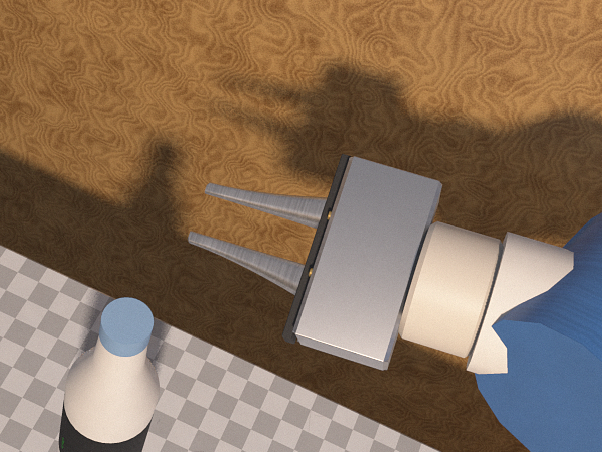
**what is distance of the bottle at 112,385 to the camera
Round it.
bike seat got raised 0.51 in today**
It's about 26 in away.

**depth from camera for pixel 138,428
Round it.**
28 in, roughly.

